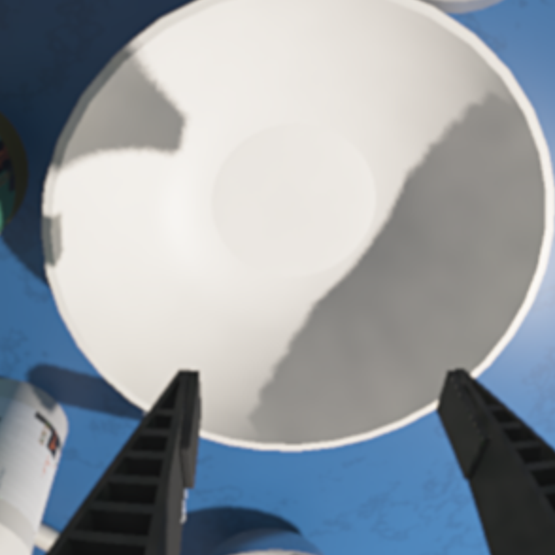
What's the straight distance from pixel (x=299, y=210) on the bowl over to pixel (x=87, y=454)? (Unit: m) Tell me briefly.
Around 0.193 metres.
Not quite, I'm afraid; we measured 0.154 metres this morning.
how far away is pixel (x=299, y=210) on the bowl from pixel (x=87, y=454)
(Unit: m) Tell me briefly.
From what you told me, 0.154 metres.
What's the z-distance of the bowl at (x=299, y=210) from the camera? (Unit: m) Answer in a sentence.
The camera is 0.156 metres from the bowl at (x=299, y=210).
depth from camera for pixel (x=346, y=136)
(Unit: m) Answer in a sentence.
The depth is 0.145 metres.
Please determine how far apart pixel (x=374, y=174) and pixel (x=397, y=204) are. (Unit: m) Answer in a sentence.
I get 0.013 metres.
